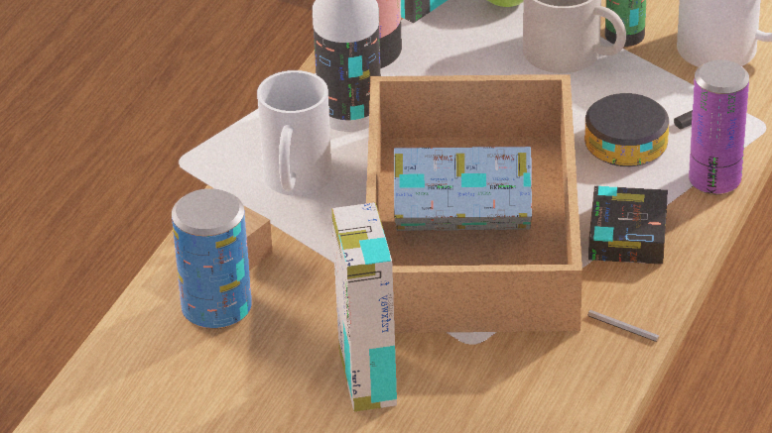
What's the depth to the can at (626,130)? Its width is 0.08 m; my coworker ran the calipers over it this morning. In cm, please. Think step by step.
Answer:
True size = 8.0 cm (as stated)
Opposite edges: (584, 129), (668, 129)
Size in pixels = 668 - 584 = 84 px
Focal length ≈ 2600 px
Distance = focal length · true size / size in pixels = 2600 · 8.0 / 84 = 247.6 cm
